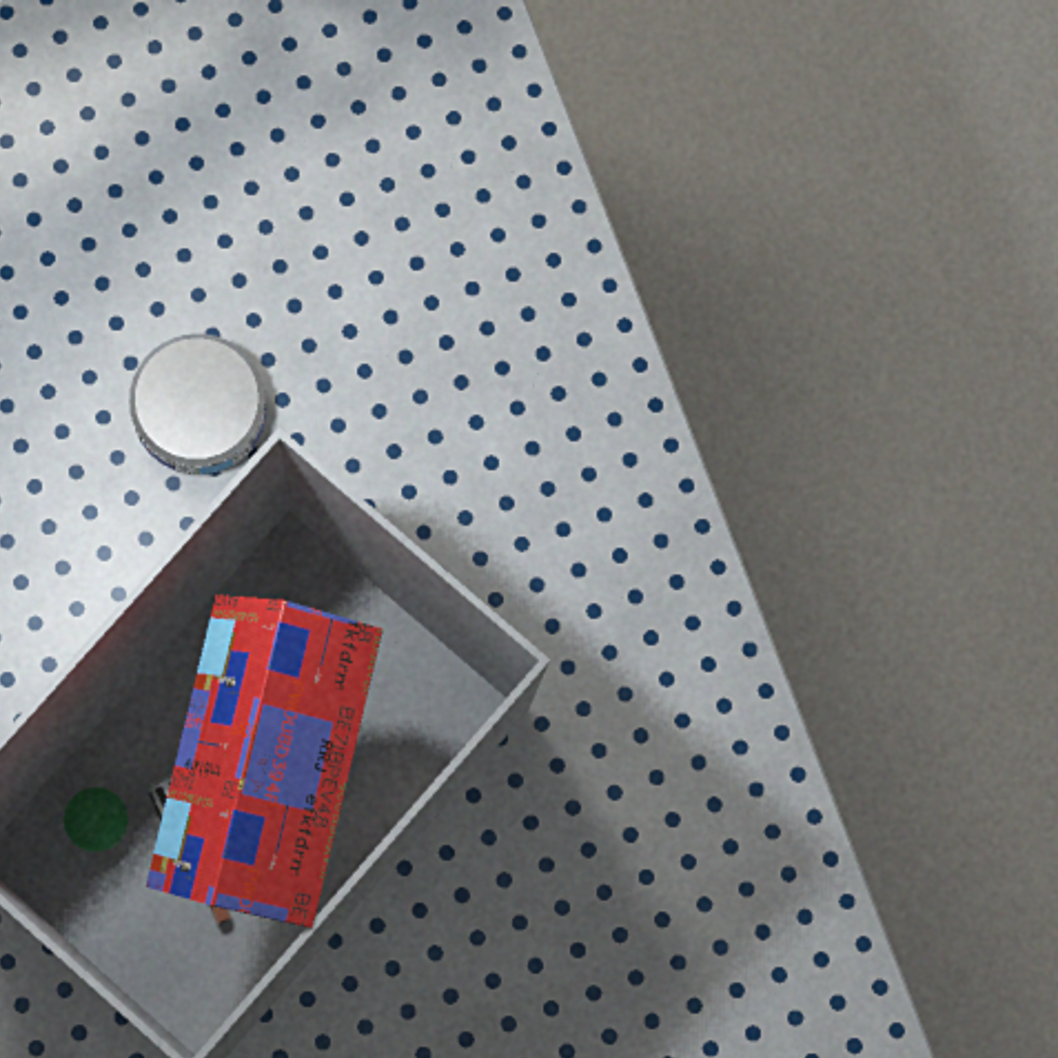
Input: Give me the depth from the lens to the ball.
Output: 186 cm
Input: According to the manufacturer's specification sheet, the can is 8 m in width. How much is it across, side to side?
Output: It looks closer to 8 cm, so I'd double-check that 8 m.
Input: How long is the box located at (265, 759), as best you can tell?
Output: 17 cm
